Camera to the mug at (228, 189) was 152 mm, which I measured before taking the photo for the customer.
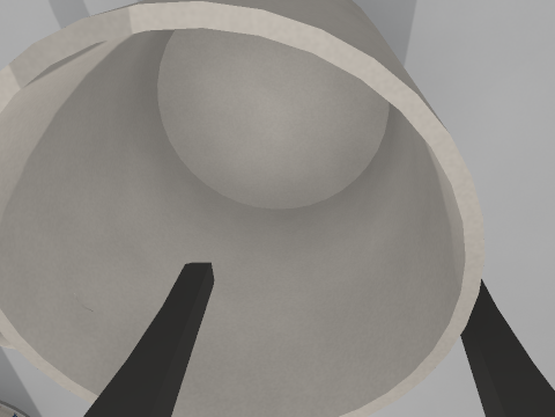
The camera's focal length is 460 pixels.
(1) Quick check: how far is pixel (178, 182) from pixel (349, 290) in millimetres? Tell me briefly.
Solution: In the real scene, pixel (178, 182) and pixel (349, 290) are separated by 64 mm, point to point.
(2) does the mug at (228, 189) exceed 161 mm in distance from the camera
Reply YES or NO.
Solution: NO.
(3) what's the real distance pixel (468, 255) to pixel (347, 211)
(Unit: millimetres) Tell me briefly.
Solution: The 3D distance between pixel (468, 255) and pixel (347, 211) comes to 74 mm.
